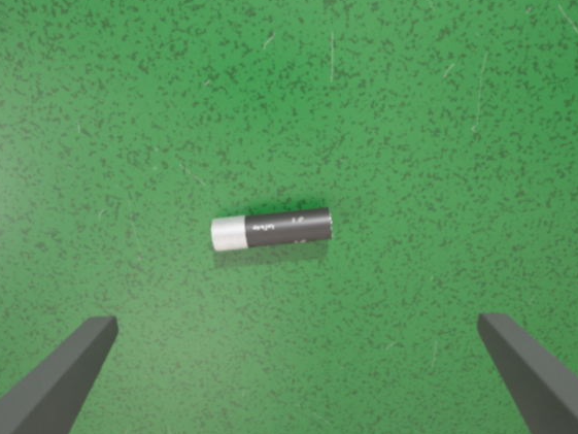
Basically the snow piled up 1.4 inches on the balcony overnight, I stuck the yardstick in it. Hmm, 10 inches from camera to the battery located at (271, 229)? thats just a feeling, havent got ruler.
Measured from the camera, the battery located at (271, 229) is 9 inches away.
